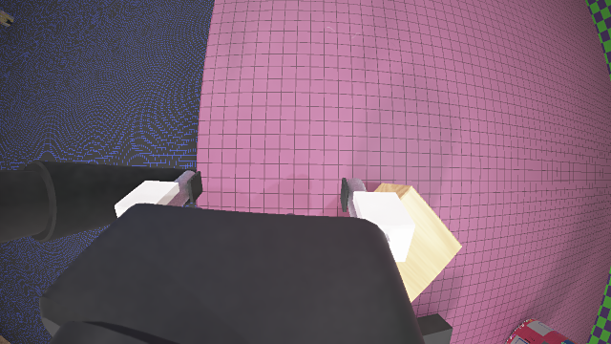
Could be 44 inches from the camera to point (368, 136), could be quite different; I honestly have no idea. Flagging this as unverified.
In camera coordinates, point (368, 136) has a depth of 8 inches.
